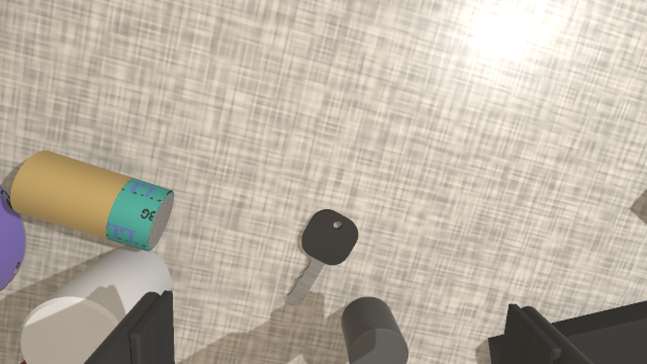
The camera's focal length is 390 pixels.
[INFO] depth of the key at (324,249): 17.5 cm.
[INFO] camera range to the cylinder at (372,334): 15.7 cm.
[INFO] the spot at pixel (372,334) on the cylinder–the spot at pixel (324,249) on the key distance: 4.1 cm.
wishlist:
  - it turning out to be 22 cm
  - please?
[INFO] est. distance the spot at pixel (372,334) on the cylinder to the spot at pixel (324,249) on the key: 4.1 cm.
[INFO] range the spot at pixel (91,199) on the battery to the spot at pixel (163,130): 3.9 cm.
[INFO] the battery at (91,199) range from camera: 14.1 cm.
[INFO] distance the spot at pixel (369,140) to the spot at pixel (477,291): 9.2 cm.
